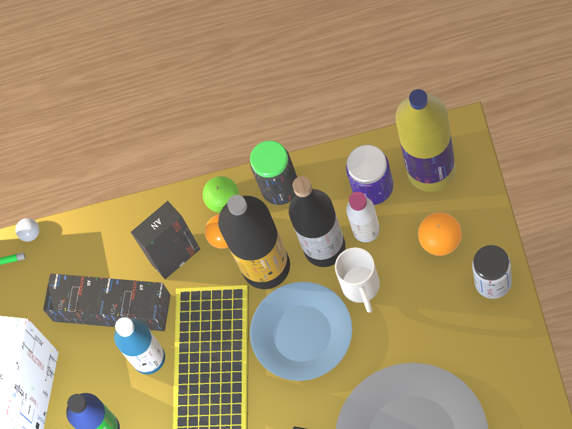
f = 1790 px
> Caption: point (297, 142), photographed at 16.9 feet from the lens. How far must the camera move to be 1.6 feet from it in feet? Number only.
15.3
